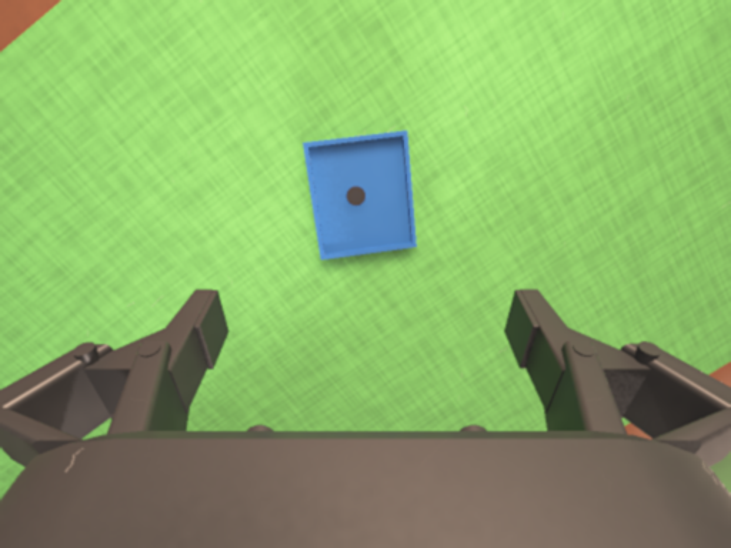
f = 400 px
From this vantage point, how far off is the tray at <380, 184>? 39.5 centimeters
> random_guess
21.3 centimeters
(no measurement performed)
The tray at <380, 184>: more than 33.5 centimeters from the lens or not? Yes
